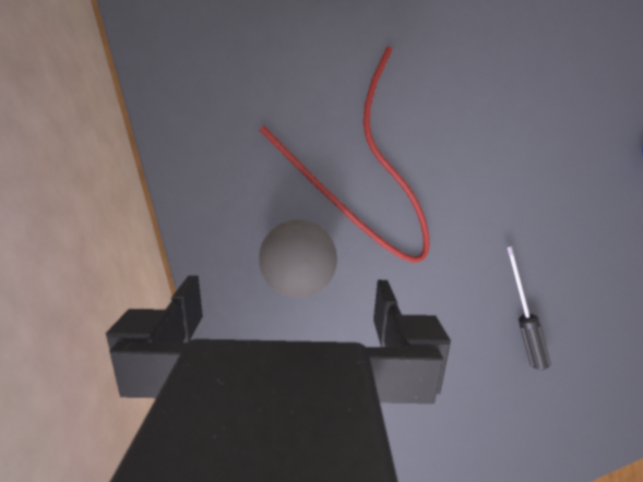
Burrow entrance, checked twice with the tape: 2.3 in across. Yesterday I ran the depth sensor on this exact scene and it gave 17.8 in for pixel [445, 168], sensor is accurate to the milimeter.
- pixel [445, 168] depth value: 17.8 in.
